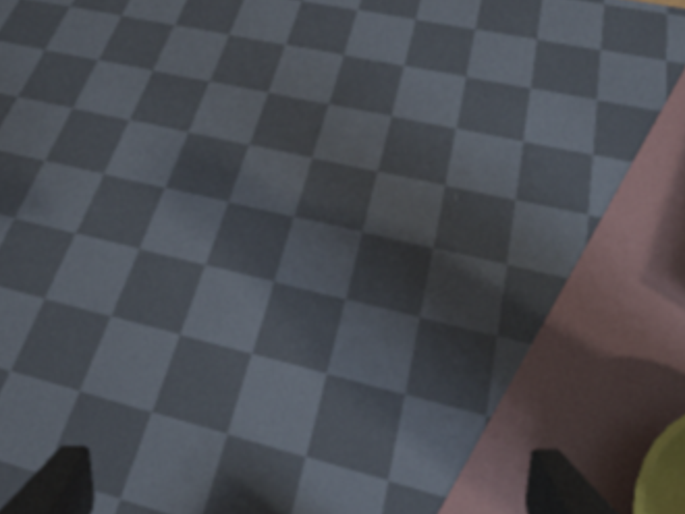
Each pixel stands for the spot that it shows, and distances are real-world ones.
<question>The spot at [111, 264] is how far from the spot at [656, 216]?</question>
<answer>9.5 inches.</answer>
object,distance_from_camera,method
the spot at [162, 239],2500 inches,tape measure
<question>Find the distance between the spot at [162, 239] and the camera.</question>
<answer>Roughly 10.8 inches. The 2500 inches figure must have the wrong number or unit.</answer>
